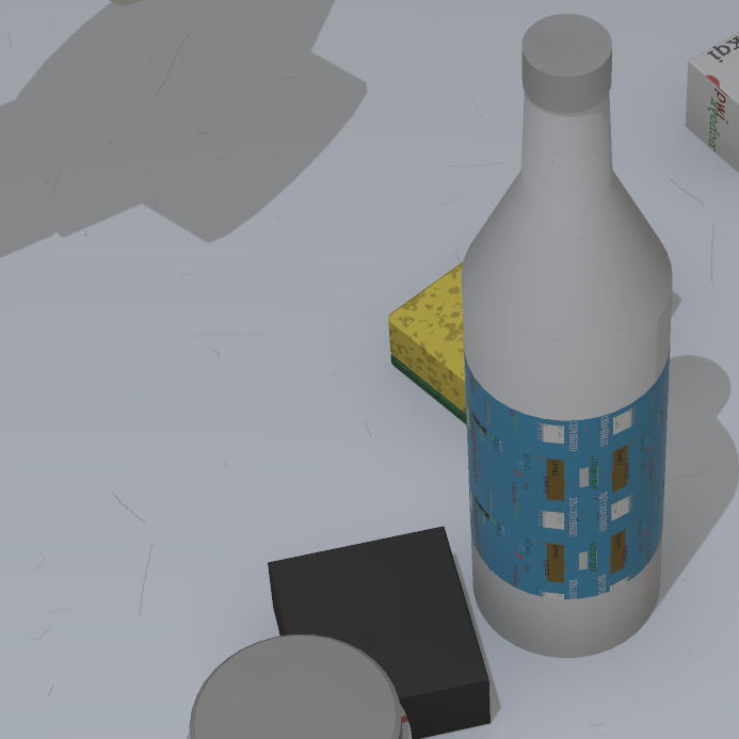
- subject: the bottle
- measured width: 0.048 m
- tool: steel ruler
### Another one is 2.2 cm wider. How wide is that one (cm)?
Going by the figure you gave, it's 7 cm.

